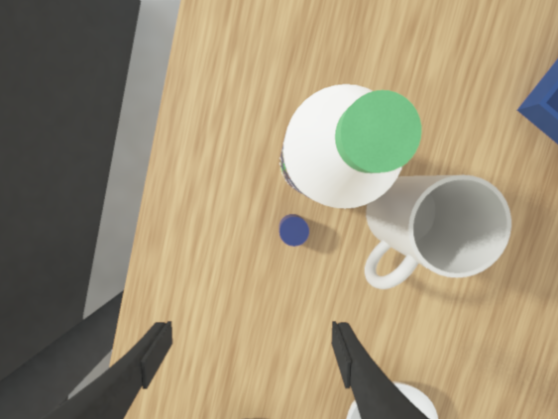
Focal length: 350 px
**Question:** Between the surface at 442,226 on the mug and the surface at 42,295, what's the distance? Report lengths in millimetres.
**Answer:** 909 mm

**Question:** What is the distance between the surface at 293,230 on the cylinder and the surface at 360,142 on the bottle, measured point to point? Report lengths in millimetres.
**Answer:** 194 mm

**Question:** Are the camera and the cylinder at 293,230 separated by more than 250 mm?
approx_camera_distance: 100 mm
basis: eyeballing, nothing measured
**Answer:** yep

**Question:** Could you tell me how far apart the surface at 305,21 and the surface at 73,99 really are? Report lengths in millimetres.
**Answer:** 678 mm

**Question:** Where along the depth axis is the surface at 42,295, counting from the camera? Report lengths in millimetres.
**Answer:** 834 mm

